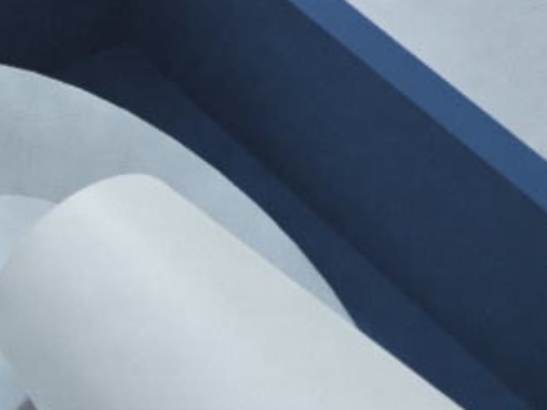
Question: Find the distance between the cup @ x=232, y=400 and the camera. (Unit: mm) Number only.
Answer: 376

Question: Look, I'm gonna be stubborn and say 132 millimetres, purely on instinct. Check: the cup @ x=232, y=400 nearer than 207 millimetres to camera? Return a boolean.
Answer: false

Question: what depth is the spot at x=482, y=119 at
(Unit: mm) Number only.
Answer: 502

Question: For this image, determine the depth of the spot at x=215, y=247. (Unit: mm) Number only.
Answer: 410

